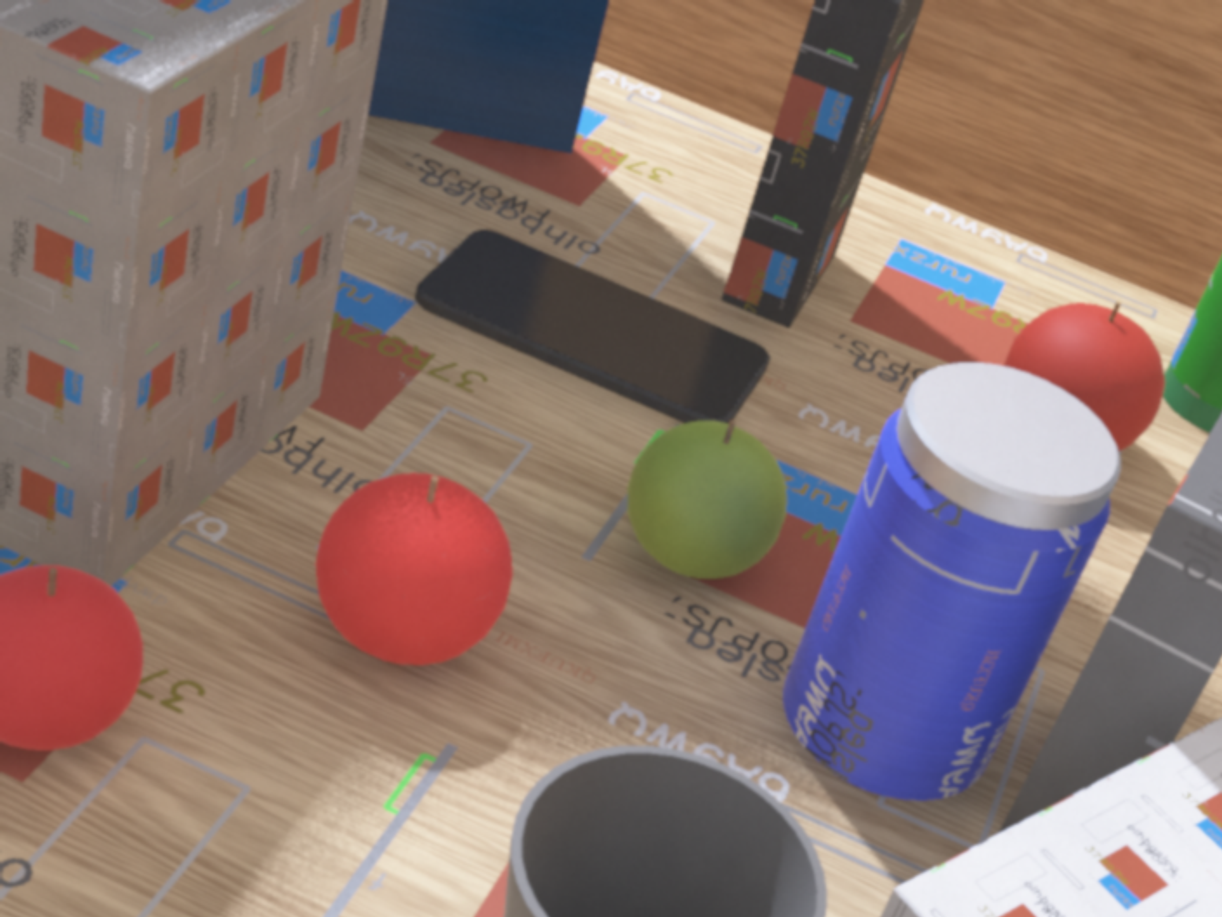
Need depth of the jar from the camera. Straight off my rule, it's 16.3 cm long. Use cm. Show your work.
True span ≈ 16.3 cm (given)
Edges: (847, 780), (1042, 378)
Span in pixels = √((1042 − 847)² + (780 − 378)²) = 447 px
Focal length ≈ 2010 px
Depth = focal length × true span / span in pixels = 2010 × 16.3 / 447 = 73.3 cm
